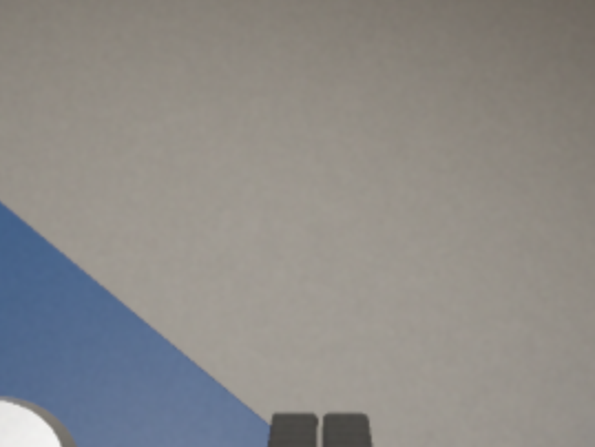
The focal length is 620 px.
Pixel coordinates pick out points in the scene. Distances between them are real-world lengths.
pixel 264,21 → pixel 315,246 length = 1.2 metres
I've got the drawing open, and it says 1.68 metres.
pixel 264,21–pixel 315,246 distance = 1.68 metres
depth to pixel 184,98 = 2.56 metres
